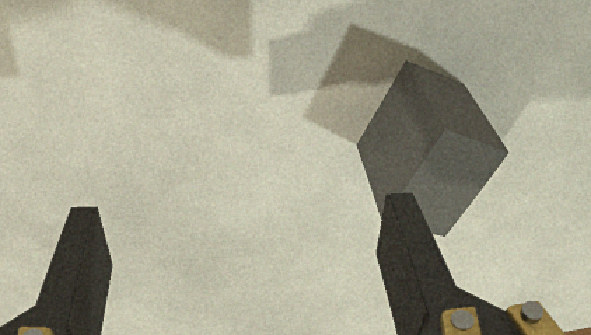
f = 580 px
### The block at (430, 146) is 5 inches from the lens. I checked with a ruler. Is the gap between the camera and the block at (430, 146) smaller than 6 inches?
yes

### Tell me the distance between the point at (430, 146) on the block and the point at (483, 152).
0.5 inches

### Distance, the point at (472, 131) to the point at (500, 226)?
3 inches

